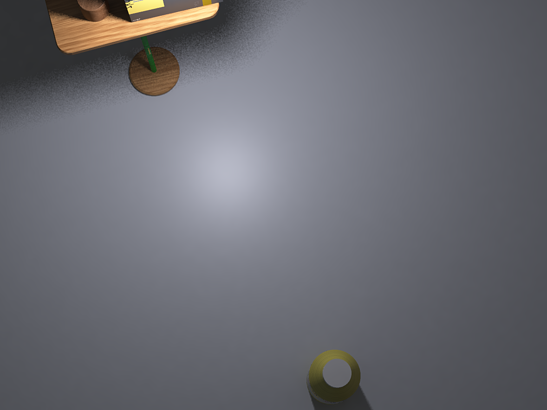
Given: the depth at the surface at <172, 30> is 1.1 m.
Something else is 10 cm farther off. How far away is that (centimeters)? 120 cm
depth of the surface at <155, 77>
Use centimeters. Roughly 108.3 cm
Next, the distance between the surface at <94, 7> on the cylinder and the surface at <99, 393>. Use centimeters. Roughly 36.6 cm
